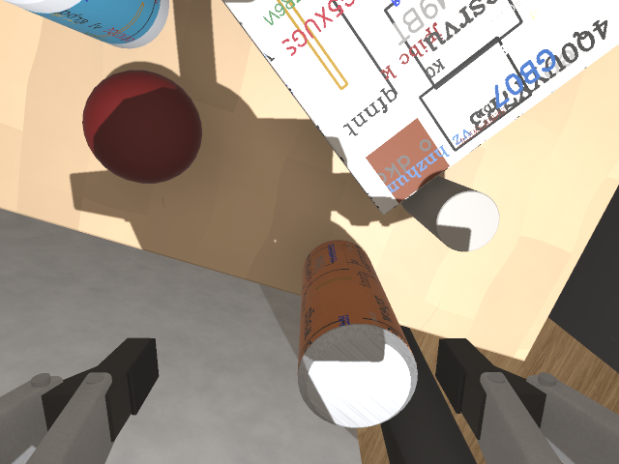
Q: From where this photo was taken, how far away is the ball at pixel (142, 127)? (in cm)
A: 20.3 centimetres
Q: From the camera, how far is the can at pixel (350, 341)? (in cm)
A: 15.9 centimetres
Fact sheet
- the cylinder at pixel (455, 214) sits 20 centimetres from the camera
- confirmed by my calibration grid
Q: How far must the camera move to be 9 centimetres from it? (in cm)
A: 11 centimetres
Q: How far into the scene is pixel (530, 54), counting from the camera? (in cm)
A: 21.3 centimetres
